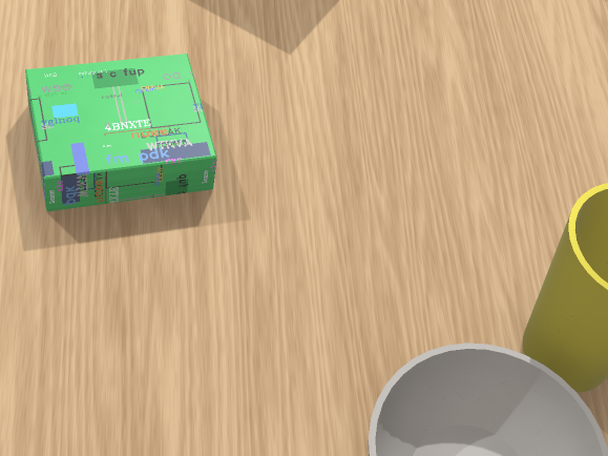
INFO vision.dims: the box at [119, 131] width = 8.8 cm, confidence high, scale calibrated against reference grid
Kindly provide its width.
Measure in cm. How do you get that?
Real span = 8.8 cm (as stated)
Answer: 8.8 cm
